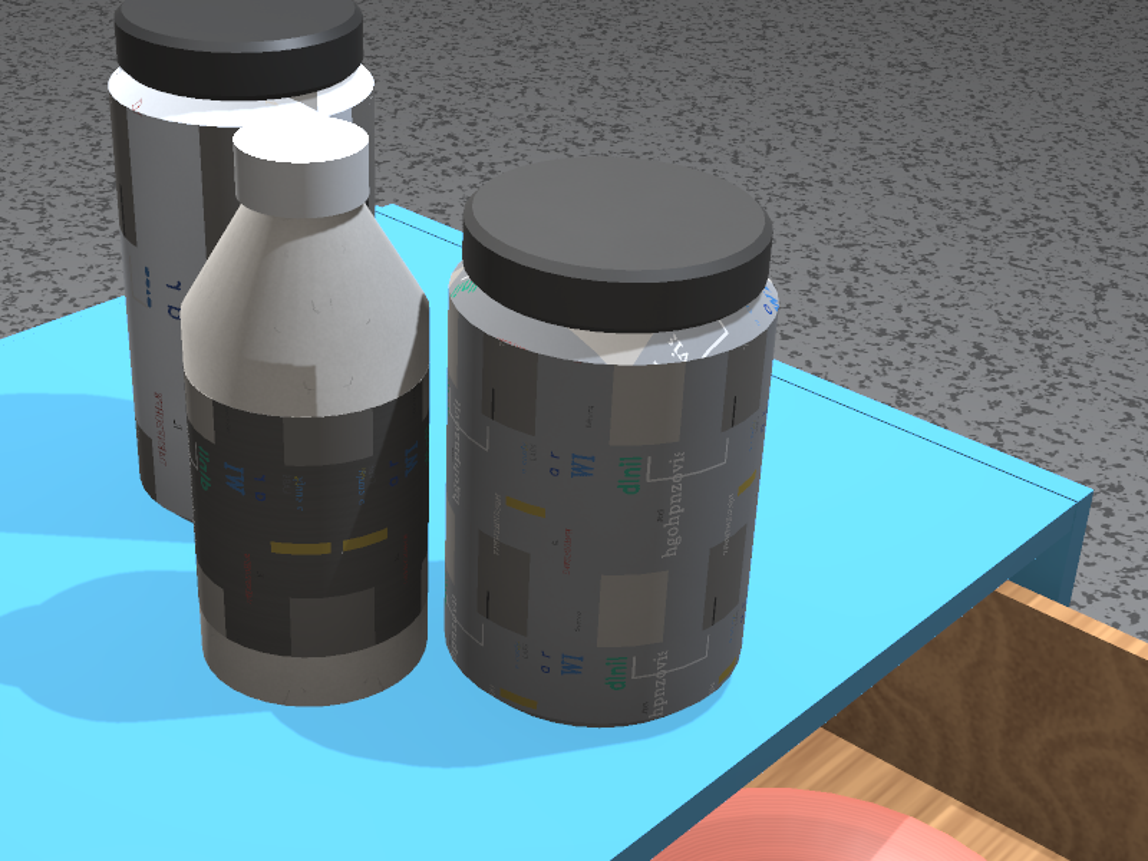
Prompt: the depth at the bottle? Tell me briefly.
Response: The bottle is at a depth of 41.7 cm.

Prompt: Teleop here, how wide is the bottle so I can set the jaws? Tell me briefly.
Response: Measured across, the bottle comes to 5.6 cm.

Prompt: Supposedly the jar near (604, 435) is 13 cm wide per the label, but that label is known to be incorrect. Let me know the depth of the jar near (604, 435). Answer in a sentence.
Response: Along the camera's viewing axis, the jar near (604, 435) is 40.6 cm out.

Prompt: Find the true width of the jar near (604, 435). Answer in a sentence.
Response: The span of the jar near (604, 435) from edge to edge is 7.4 cm.

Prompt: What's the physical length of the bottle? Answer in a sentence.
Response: The span of the bottle along its longest direction is 14.3 cm.

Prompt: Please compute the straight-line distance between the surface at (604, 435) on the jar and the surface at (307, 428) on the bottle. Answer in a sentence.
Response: In the real scene, the surface at (604, 435) on the jar and the surface at (307, 428) on the bottle are separated by 6.8 cm, point to point.

